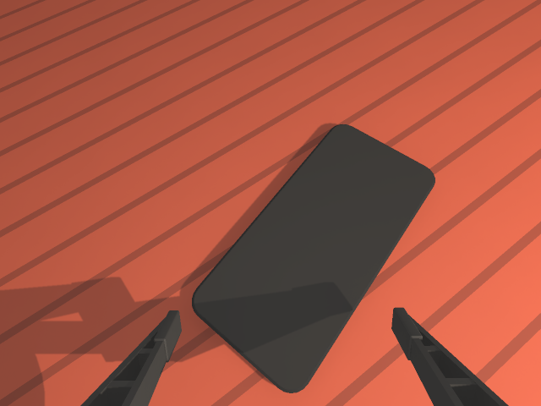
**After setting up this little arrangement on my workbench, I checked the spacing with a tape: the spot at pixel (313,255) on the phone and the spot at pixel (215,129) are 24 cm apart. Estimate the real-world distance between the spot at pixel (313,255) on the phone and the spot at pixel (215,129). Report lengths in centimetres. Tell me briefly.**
24 cm, as you mentioned.

